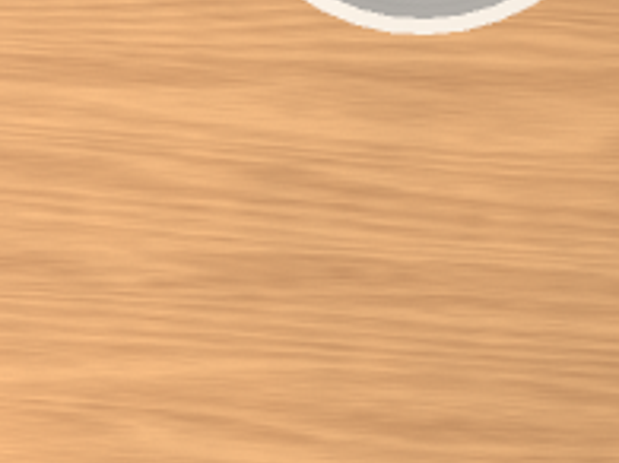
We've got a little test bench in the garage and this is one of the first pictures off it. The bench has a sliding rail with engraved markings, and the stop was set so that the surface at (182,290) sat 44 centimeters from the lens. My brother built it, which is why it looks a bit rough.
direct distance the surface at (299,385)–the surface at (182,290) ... 4 centimeters.
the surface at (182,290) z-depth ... 44 centimeters.
